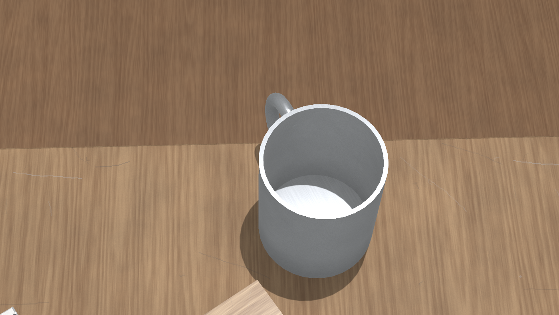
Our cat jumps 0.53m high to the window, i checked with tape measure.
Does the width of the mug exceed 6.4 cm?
Yes

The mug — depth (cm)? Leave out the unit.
75.6

